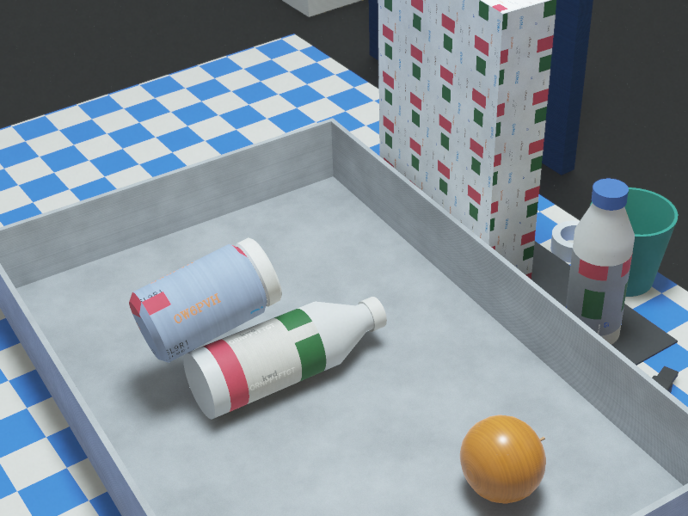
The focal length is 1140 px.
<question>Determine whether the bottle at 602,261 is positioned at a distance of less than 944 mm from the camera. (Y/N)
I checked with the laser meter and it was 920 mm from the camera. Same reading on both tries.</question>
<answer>Y</answer>
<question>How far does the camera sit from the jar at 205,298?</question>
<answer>about 883 mm</answer>
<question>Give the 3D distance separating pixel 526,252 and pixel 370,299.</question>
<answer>about 153 mm</answer>
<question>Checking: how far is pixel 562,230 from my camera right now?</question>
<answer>about 1089 mm</answer>
